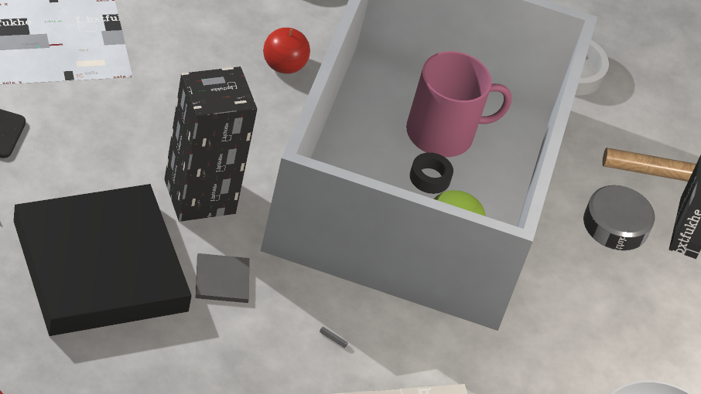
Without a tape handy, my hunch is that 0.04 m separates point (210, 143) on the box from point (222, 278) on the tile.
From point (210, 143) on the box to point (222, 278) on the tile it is 0.16 m.
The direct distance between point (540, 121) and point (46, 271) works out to 0.71 m.
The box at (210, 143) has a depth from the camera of 2.25 m.
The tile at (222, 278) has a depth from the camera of 2.29 m.
